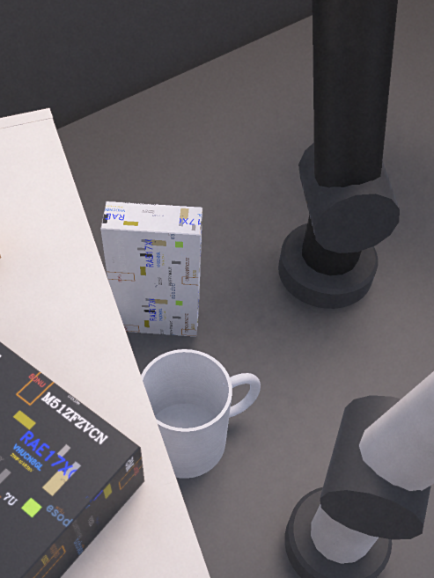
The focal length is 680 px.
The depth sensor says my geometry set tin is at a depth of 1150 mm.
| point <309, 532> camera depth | 593 mm. |
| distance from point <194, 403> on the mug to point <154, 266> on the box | 150 mm. |
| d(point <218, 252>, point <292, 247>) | 93 mm. |
